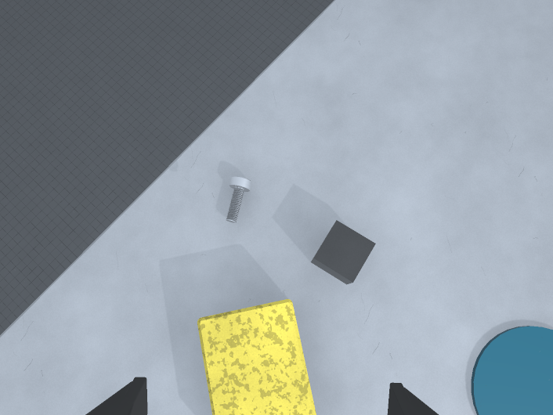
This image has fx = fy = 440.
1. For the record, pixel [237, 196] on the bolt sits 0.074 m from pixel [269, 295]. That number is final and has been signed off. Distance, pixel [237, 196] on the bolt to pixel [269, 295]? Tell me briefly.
0.074 m
